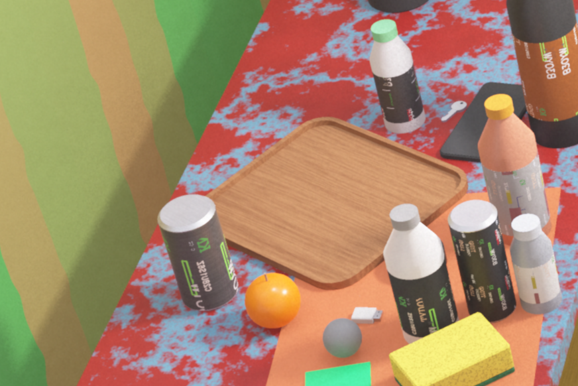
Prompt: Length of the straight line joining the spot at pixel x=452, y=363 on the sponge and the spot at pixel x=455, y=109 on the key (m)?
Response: 0.51

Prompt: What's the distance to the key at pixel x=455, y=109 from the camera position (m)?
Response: 2.96

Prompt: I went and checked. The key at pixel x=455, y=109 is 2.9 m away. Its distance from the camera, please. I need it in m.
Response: 2.9

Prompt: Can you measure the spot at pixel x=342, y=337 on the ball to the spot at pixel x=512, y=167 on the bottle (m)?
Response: 0.26

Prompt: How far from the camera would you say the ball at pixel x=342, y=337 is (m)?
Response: 2.56

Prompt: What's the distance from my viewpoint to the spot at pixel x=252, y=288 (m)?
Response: 2.63

